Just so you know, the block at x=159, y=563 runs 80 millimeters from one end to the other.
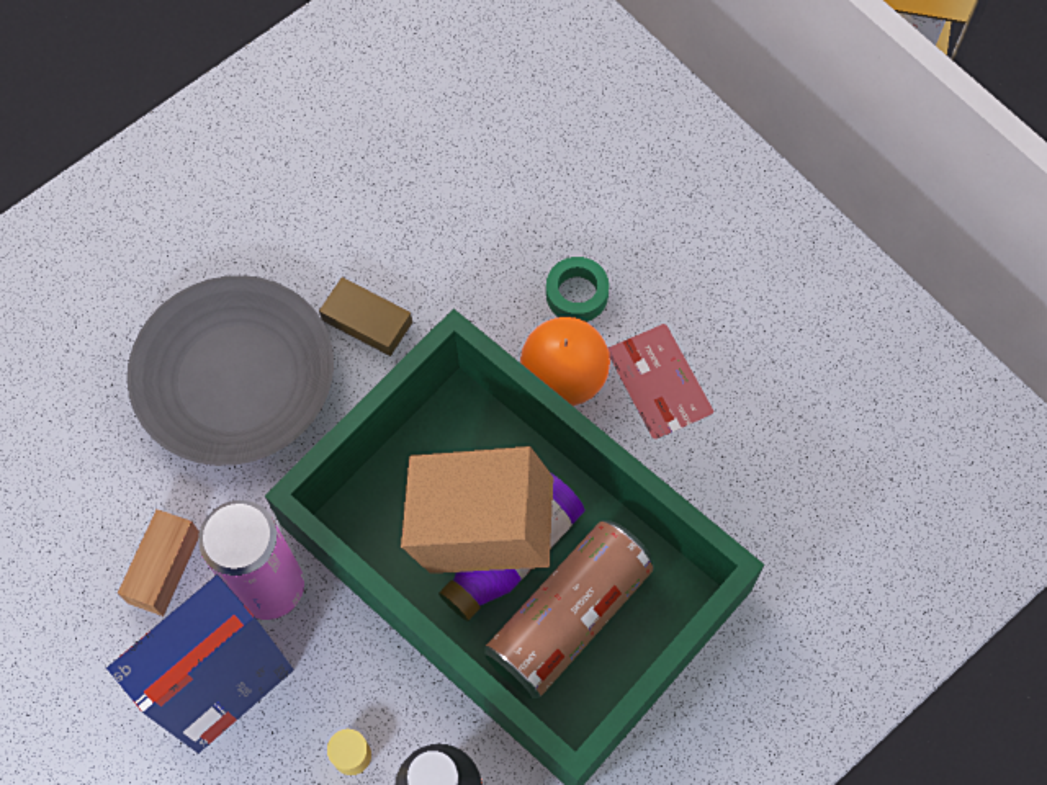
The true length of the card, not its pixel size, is 95 millimeters.
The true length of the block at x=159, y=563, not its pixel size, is 80 millimeters.
